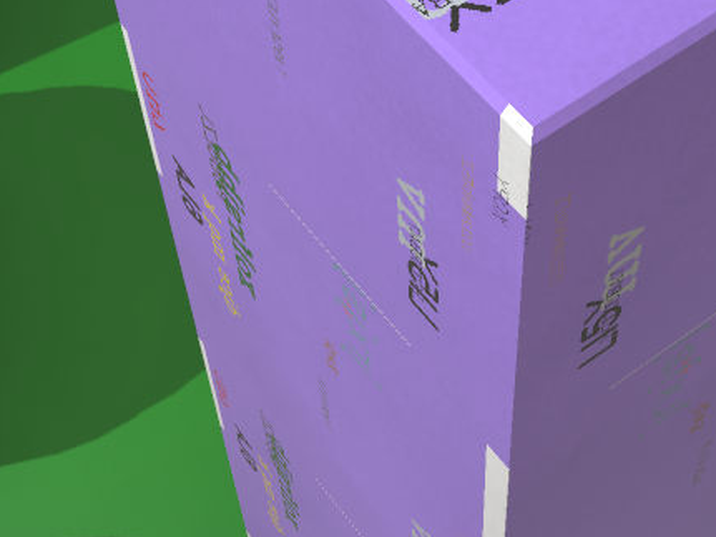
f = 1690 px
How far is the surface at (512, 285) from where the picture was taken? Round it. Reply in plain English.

Close to 14 centimetres.

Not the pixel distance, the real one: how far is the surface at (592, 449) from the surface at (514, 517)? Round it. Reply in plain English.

I'd say 1 centimetre.

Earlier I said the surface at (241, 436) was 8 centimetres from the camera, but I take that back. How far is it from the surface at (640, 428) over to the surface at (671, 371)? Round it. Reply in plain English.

Looks like 1 centimetre.

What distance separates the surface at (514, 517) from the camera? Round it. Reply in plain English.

It's roughly 18 centimetres from the lens.

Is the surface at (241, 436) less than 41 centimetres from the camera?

yes

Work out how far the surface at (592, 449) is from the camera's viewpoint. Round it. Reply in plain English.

Maybe 18 centimetres.

